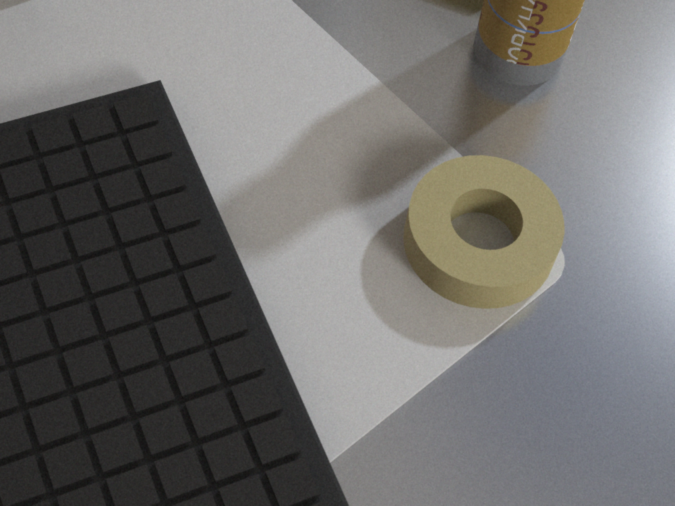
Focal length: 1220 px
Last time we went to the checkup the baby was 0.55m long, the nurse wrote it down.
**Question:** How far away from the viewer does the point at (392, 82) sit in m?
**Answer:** 0.596

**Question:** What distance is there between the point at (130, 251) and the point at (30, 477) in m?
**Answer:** 0.105

